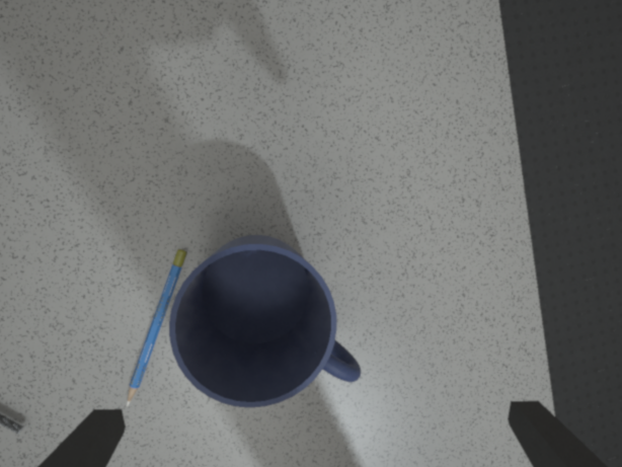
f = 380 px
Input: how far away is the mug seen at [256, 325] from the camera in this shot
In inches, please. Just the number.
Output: 11.5
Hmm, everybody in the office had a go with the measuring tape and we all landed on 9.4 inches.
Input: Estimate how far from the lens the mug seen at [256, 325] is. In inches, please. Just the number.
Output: 9.4
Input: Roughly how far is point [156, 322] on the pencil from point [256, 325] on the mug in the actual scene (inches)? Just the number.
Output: 2.3
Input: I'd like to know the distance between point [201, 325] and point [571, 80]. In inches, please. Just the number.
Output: 40.1
